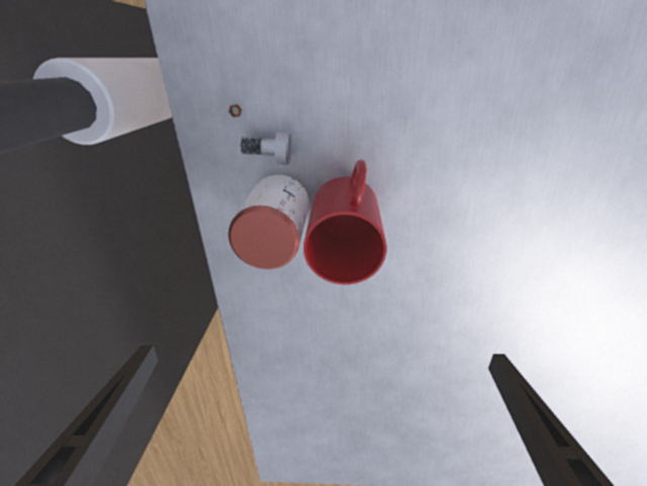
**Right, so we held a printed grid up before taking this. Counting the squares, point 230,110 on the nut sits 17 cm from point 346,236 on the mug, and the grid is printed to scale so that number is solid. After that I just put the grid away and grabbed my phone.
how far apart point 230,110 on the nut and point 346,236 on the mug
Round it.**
17 cm

